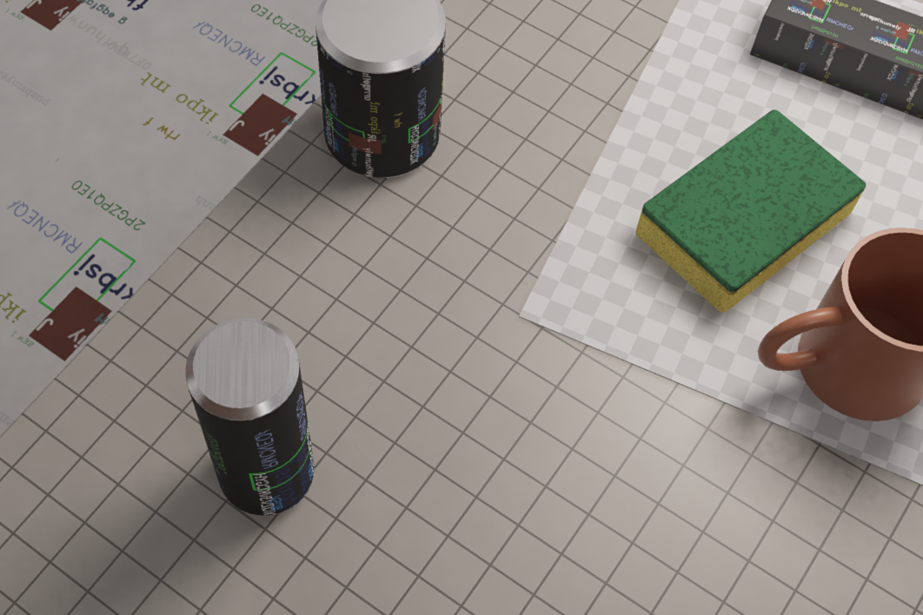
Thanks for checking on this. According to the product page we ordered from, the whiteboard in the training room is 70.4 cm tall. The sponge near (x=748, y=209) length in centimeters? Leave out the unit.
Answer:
11.9
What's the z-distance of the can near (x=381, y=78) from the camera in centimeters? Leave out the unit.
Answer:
72
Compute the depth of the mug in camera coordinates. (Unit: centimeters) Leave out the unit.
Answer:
67.3
